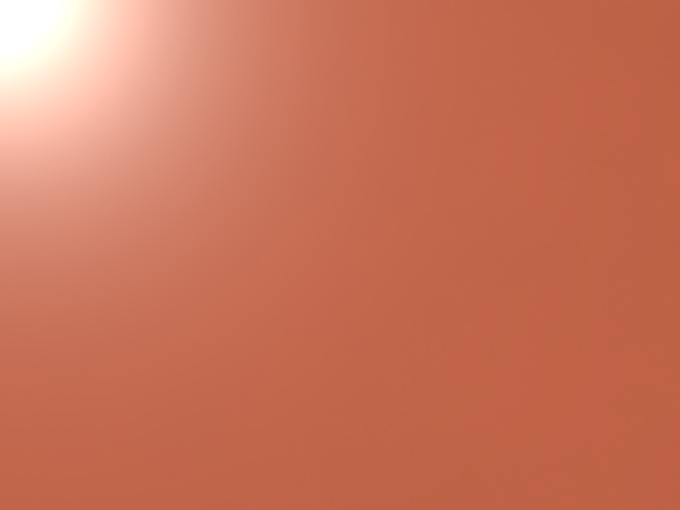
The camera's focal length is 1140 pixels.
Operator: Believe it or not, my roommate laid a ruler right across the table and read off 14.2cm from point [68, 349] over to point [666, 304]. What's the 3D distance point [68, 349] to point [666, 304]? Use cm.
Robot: 14.2
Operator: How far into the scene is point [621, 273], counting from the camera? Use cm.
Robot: 27.1
